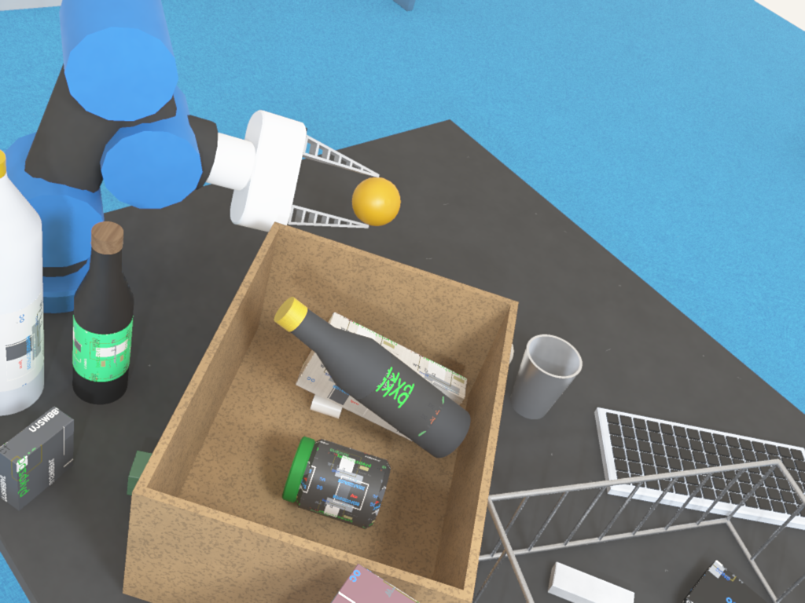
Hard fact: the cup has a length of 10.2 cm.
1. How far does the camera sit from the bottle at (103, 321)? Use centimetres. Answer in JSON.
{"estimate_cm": 89.2}
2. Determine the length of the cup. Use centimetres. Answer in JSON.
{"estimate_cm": 10.2}
